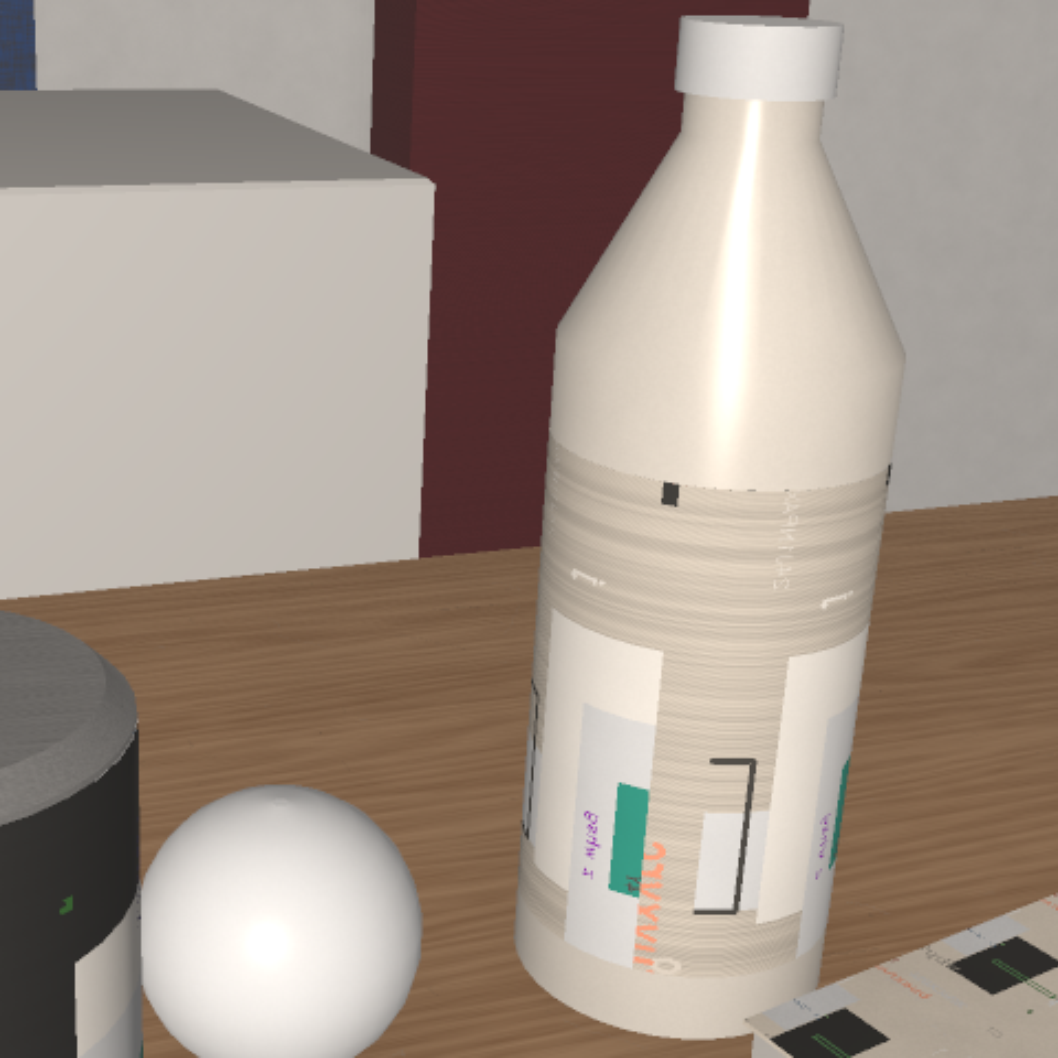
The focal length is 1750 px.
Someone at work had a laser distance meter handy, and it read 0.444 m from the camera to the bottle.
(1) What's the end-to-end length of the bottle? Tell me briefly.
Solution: 0.276 m end to end.
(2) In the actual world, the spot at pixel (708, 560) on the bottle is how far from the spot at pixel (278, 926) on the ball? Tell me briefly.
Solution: It comes to 0.142 m.
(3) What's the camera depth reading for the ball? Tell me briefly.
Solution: 0.431 m.
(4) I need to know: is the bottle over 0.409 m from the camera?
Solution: yes
